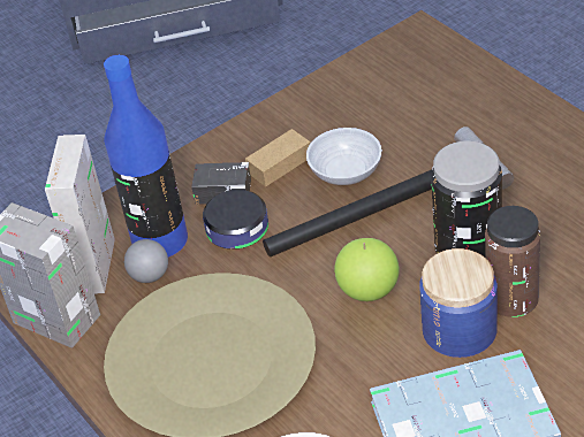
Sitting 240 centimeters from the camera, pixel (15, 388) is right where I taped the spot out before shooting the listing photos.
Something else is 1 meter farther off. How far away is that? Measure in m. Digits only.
3.4
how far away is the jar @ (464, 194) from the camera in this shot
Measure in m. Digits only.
1.52
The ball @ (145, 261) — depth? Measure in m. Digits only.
1.61
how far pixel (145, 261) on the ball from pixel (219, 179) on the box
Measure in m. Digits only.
0.17
